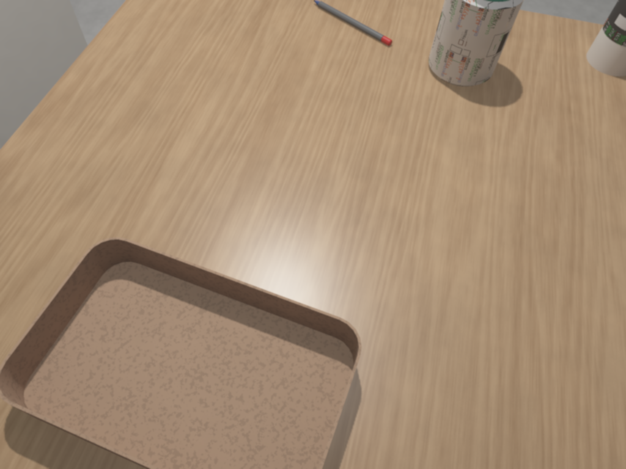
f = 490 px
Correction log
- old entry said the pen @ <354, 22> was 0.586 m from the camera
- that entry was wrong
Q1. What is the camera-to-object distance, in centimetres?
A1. The pen @ <354, 22> has a depth from the camera of 64.2 centimetres.

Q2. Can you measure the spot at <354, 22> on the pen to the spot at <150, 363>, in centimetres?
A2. The 3D distance between the spot at <354, 22> on the pen and the spot at <150, 363> comes to 49.3 centimetres.

